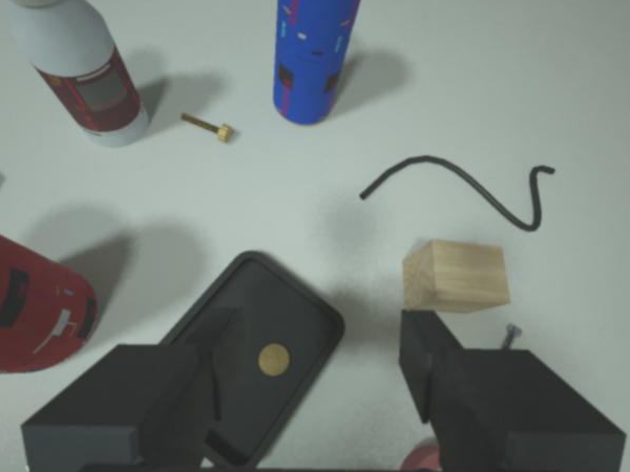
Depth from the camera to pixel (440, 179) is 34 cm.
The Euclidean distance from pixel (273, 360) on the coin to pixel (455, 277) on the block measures 14.5 cm.
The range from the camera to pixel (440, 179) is 34 cm.
